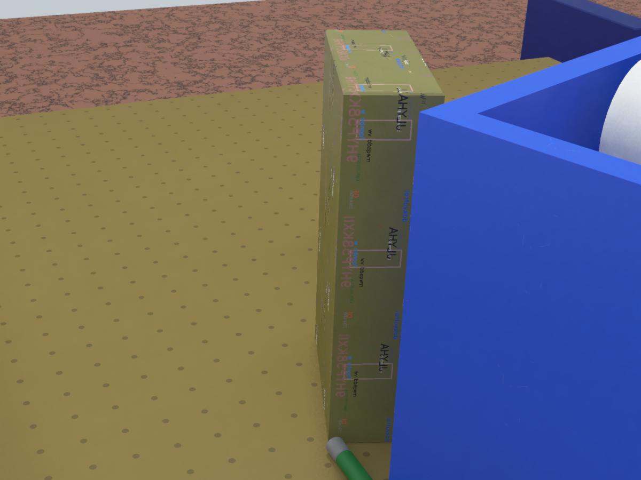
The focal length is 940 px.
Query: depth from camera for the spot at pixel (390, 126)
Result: 35.6cm
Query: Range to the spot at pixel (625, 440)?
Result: 29.6cm
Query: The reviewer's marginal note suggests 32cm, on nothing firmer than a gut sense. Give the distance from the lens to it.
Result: 29.6cm
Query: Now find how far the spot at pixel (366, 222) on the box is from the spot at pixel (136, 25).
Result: 434.5cm
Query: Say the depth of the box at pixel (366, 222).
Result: 37.4cm
